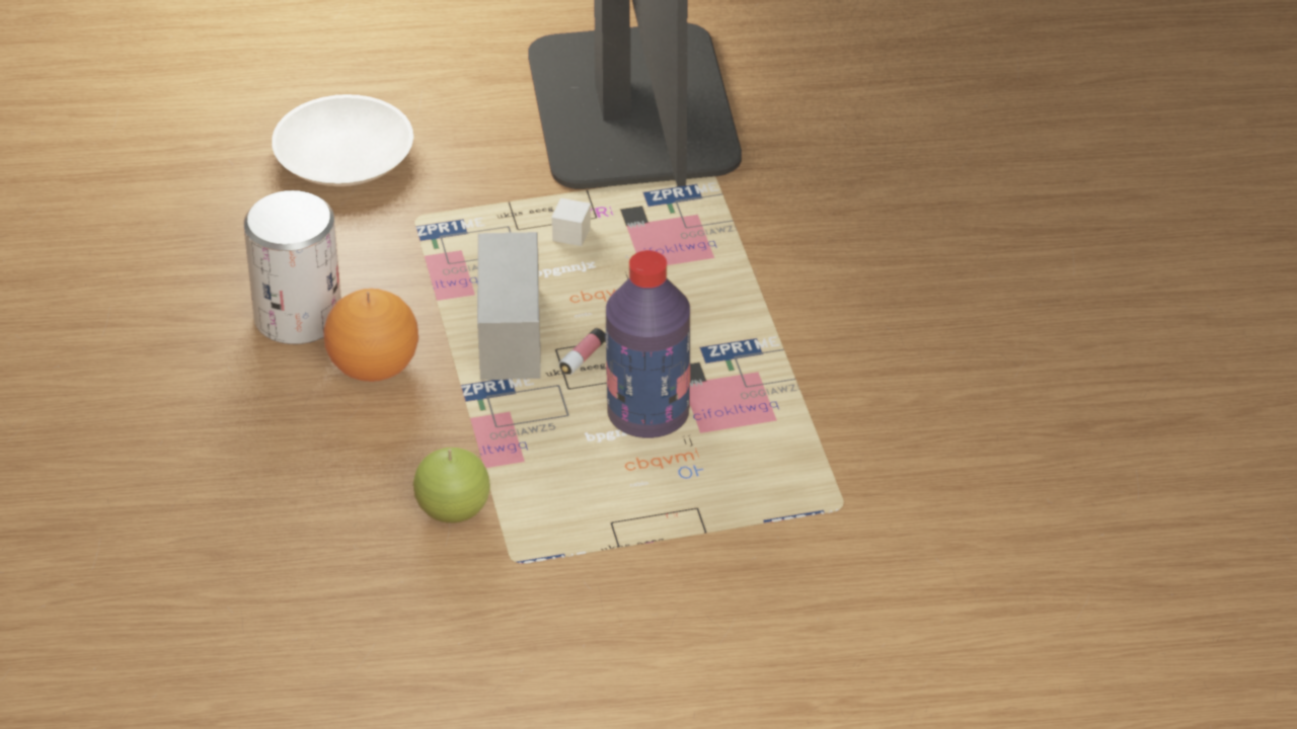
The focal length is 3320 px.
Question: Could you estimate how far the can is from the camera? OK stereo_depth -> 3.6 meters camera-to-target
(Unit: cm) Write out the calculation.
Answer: Depth = 360.0 cm (given)
Answer: 360.0 cm
